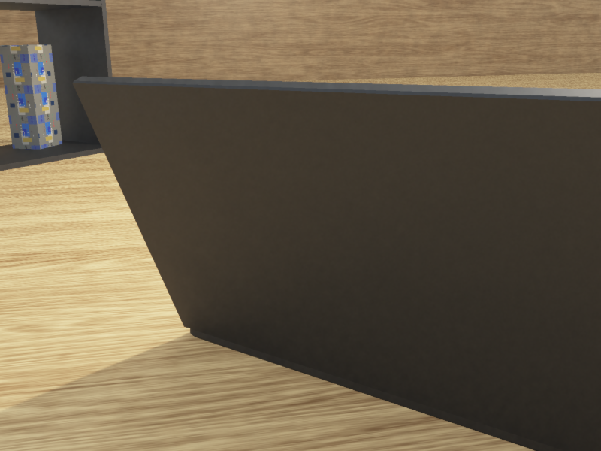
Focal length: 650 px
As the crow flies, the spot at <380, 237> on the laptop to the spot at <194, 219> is 129 millimeters.
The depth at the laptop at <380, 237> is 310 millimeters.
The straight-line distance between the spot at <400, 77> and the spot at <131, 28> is 1576 millimeters.
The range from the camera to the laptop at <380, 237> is 310 millimeters.
